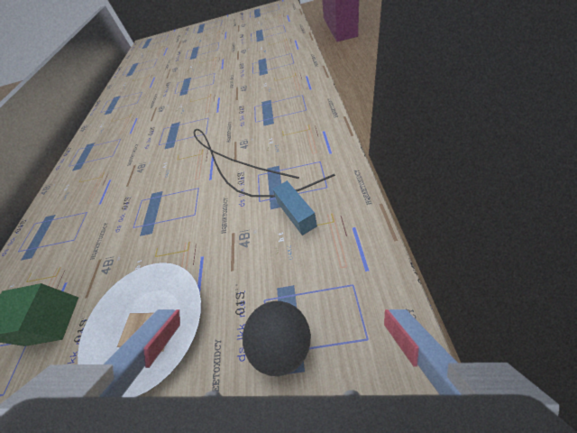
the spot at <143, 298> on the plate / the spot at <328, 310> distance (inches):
9.5
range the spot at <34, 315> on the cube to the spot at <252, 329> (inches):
11
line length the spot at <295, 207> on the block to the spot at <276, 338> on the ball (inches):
6.6
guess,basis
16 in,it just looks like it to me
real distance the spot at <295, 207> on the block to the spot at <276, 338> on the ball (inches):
6.6
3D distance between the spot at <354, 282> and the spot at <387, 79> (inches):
43.4
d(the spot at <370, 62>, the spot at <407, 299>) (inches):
101
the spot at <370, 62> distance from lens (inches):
90.1
